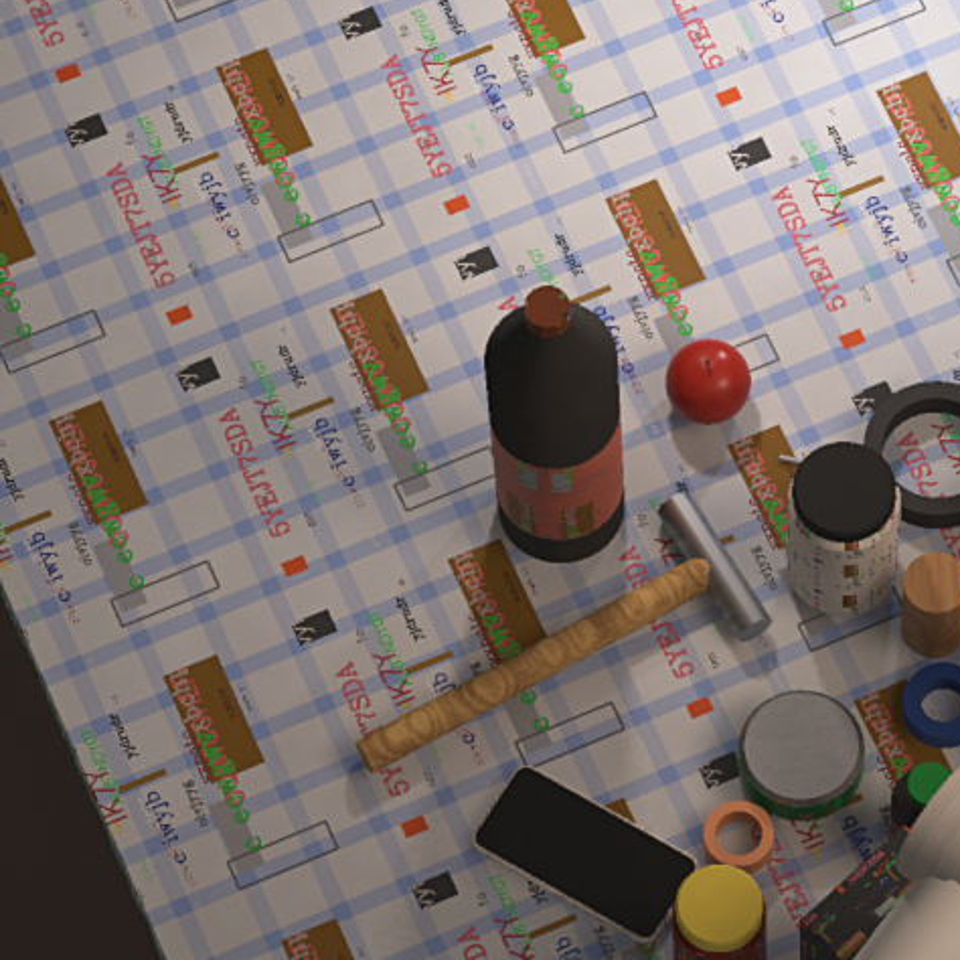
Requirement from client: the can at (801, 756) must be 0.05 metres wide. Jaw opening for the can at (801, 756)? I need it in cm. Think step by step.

Depth ≈ 419.9 cm
Edges: (740, 756), (863, 756)
Size in the image = 863 - 740 = 123 px
Focal length ≈ 6240 px
Physical size = depth × size in the image / focal length = 419.9 × 123 / 6240 = 8.3 cm
